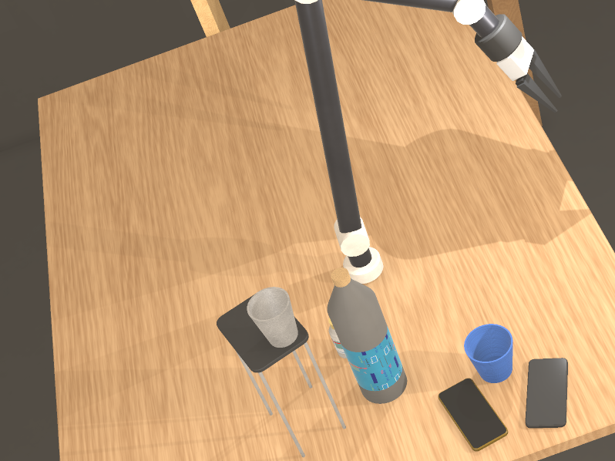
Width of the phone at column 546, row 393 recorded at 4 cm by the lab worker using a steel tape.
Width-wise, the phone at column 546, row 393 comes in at 4 cm.
